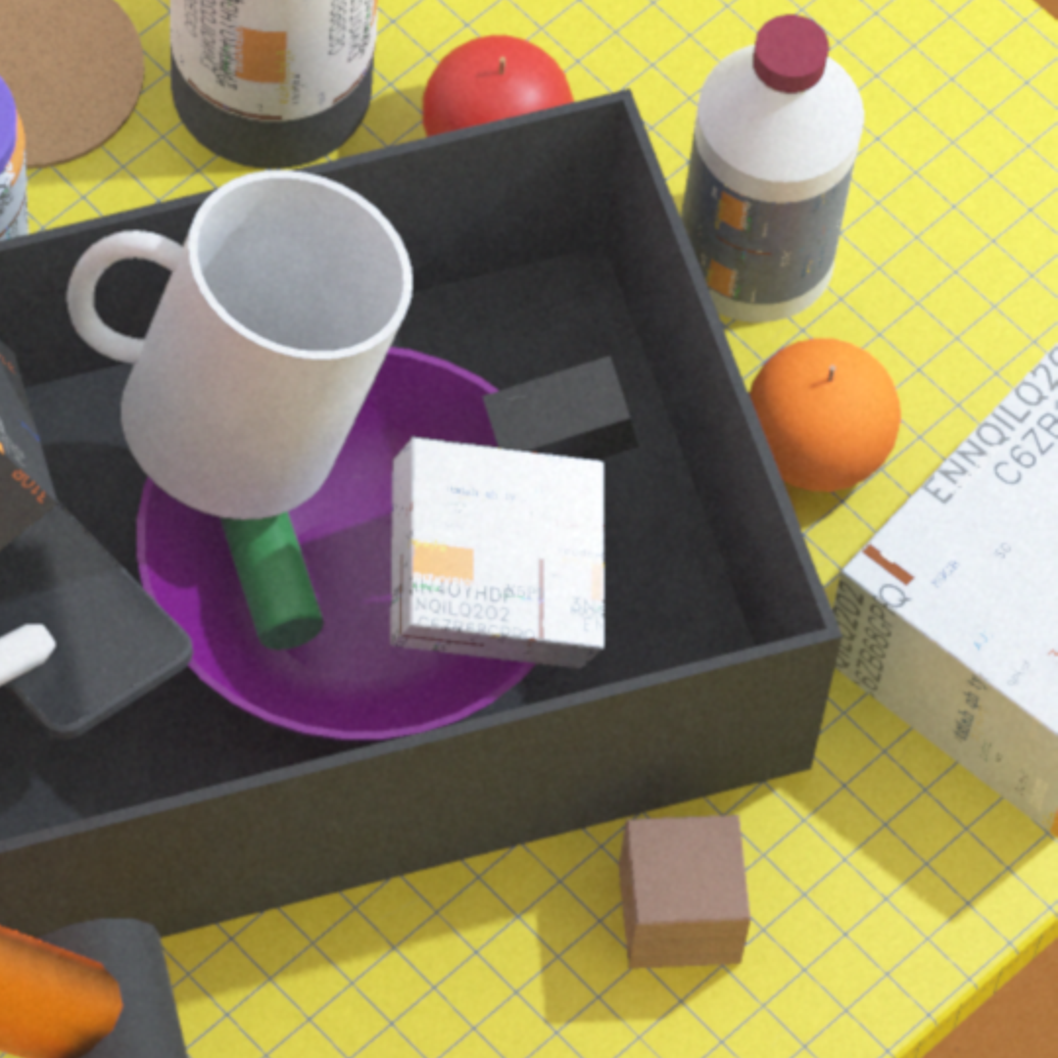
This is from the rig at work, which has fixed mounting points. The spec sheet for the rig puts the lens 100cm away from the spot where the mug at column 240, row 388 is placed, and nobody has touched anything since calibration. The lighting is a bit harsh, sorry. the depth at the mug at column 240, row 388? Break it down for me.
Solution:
Depth = 100.0 cm (your figure)
Answer: 100.0 cm
